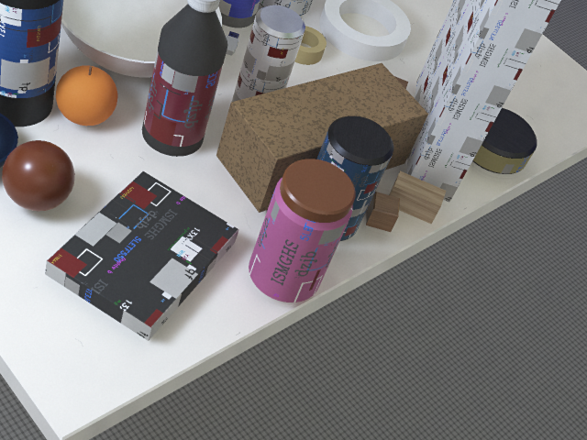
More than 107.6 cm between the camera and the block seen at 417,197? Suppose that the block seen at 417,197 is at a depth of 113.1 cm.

yes

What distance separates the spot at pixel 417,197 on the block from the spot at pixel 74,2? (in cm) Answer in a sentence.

It comes to 47.7 cm.

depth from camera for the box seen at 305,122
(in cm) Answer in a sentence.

The depth is 108.3 cm.

